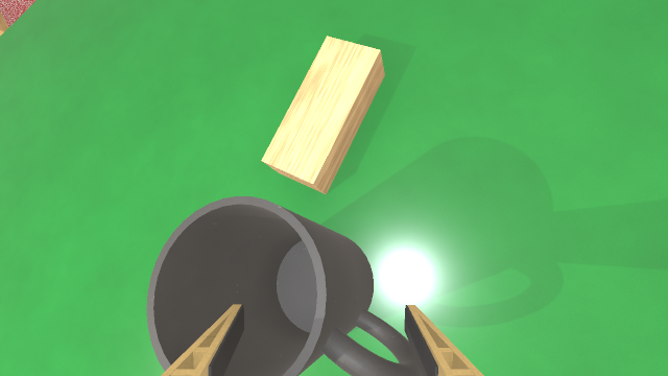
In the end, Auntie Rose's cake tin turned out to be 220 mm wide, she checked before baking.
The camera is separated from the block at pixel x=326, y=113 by 208 mm.
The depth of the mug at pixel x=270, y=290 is 204 mm.
